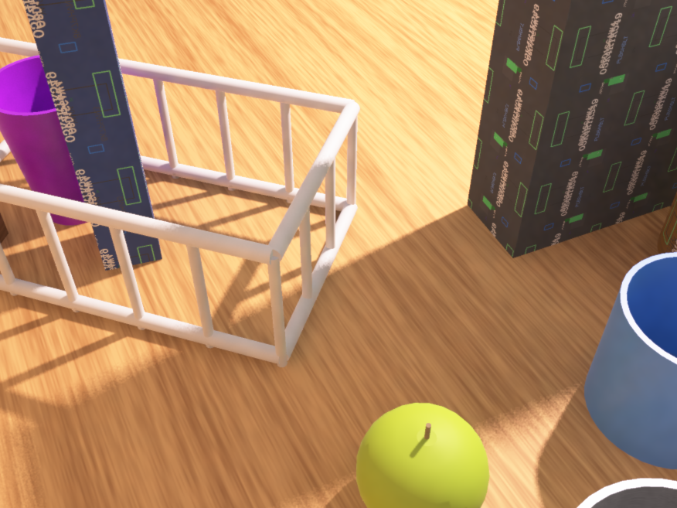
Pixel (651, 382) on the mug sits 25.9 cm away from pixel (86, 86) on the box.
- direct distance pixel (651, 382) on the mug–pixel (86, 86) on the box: 25.9 cm
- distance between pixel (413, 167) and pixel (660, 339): 17.4 cm
